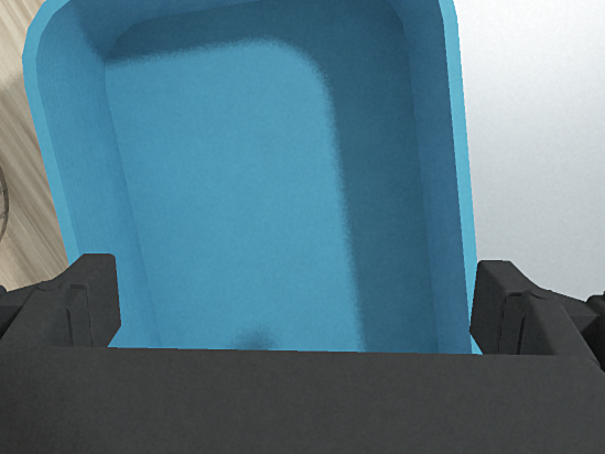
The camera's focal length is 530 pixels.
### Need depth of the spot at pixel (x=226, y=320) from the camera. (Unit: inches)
around 10.4 in

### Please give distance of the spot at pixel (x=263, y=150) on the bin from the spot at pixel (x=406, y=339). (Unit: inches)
around 4.6 in

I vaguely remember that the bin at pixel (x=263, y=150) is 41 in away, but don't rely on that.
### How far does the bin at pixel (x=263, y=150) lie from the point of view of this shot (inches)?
around 9.6 in

